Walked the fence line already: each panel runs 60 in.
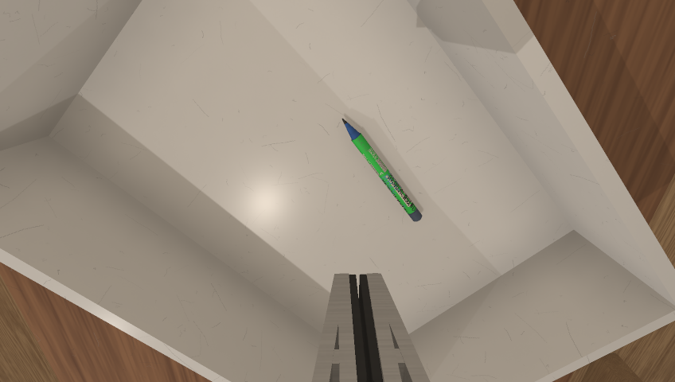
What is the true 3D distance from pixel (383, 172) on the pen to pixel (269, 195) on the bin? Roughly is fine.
3 in.
